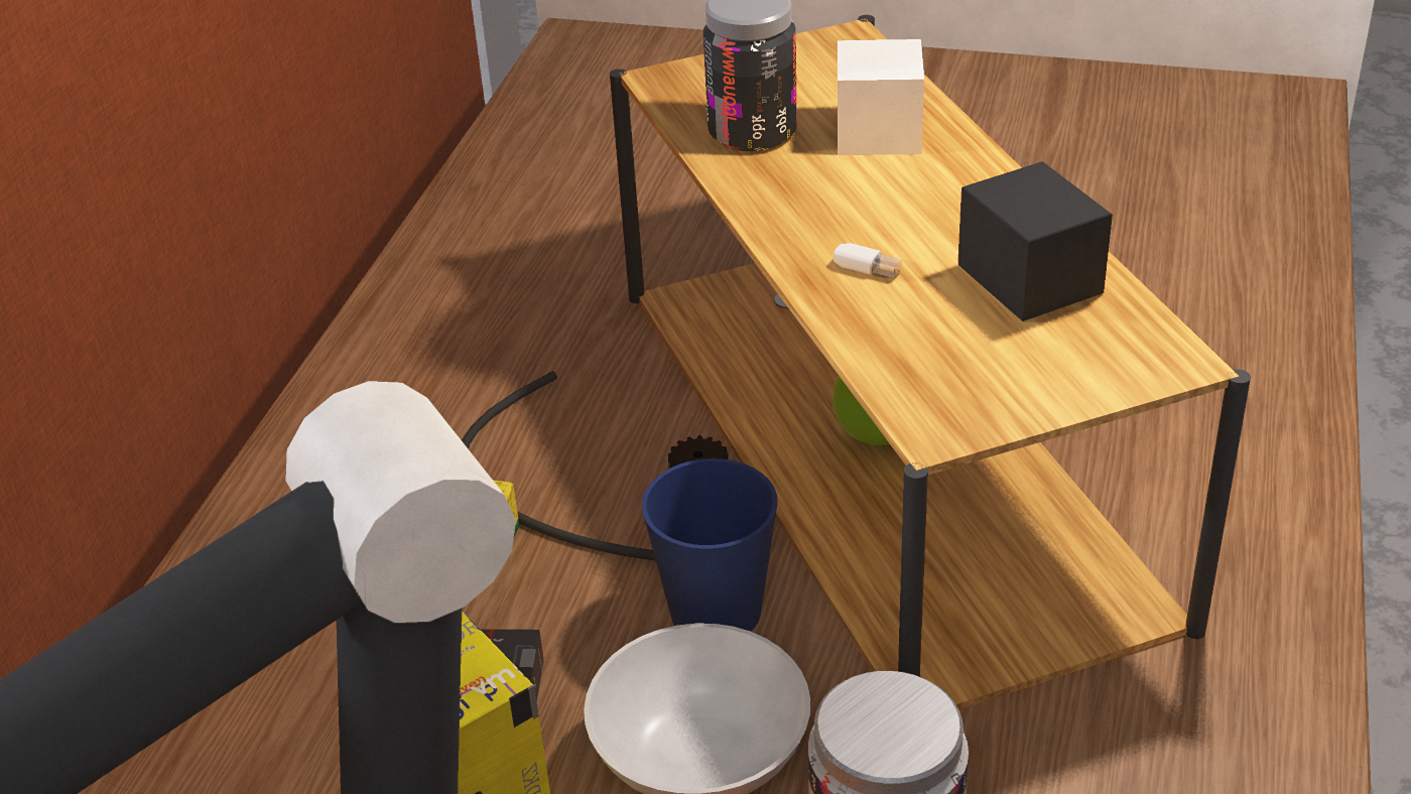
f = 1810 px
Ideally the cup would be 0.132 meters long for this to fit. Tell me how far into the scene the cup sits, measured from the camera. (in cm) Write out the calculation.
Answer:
True span ≈ 10.6 cm
Endpoints: (700, 623), (713, 458)
Span in the image = sqrt((713 - 700)^2 + (623 - 458)^2) = 166 px
Depth = focal length * true span / span in the image = 1810 * 10.6 / 166 = 115.6 cm
